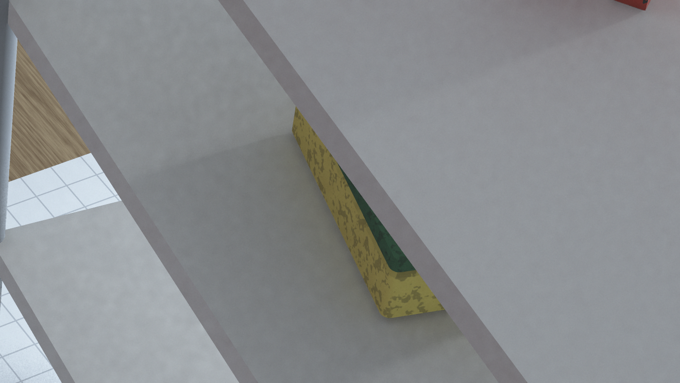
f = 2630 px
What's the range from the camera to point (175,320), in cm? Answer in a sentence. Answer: The depth is 111.7 centimeters.
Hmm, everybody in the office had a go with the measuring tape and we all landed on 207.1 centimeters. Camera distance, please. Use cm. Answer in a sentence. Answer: The camera is 207.1 centimeters from point (175,320).
